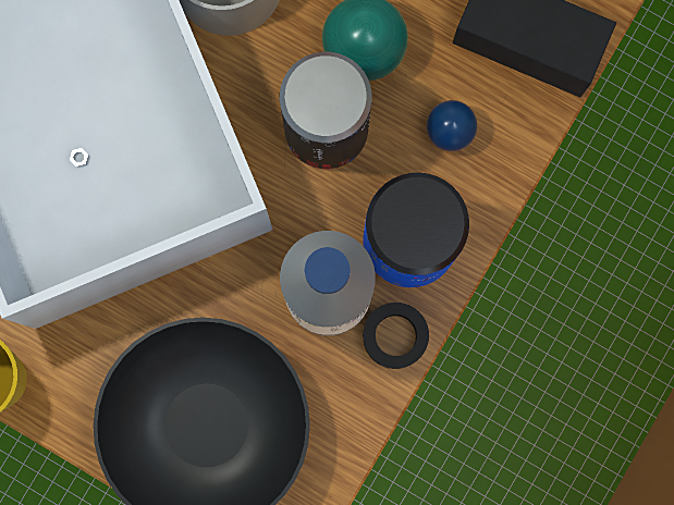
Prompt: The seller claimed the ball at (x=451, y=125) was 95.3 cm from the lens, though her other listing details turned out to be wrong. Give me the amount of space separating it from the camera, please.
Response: 115.2 cm

